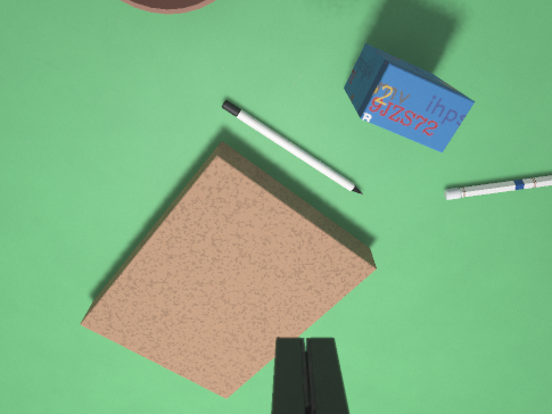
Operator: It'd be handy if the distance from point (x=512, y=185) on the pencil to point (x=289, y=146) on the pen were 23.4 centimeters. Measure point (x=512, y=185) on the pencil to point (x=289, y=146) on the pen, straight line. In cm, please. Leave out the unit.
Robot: 20.4
